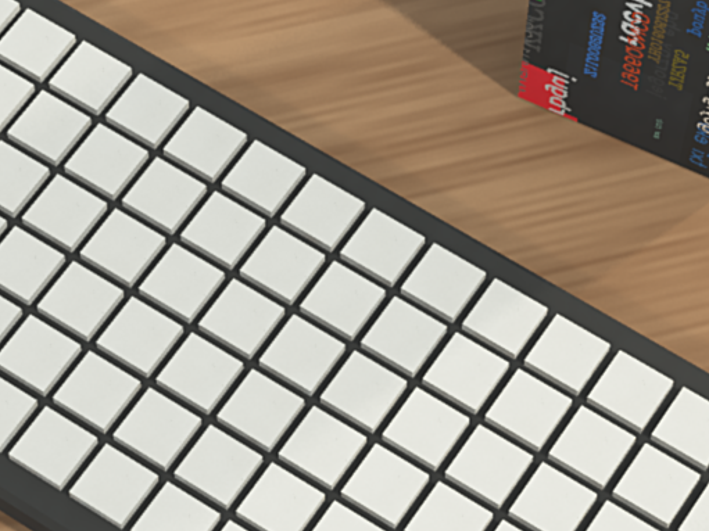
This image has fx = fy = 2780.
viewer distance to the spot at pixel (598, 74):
748 mm
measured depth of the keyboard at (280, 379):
718 mm
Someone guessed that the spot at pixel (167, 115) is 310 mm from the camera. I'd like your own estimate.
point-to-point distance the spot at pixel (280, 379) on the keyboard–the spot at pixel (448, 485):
52 mm
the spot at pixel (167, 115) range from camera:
751 mm
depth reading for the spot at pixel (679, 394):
713 mm
